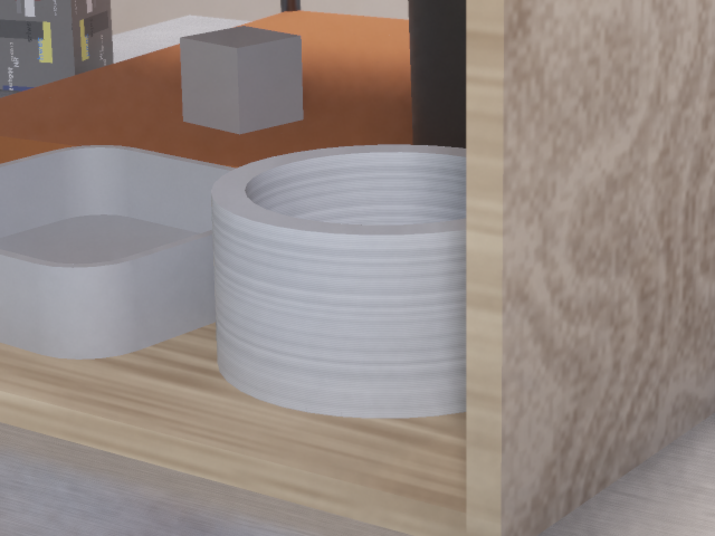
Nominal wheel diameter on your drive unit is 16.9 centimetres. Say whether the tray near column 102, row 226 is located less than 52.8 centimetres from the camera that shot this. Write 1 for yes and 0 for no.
0
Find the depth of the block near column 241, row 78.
78.8 centimetres.
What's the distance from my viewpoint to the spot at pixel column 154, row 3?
445.4 centimetres.
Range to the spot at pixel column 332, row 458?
48.9 centimetres.
